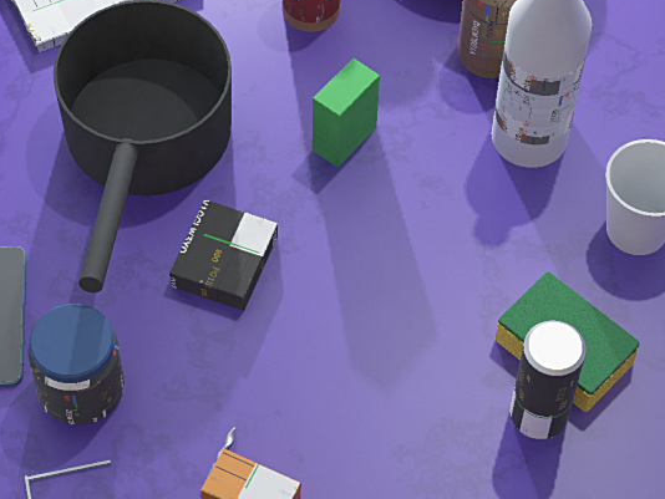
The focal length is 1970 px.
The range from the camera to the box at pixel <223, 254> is 1.85m.
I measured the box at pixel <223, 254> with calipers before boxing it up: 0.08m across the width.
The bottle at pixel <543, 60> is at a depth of 1.82m.
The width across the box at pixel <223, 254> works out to 0.08m.
